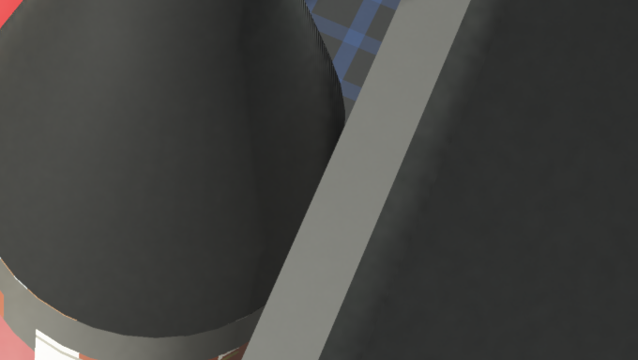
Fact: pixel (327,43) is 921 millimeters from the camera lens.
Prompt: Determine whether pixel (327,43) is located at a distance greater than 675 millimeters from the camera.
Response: yes

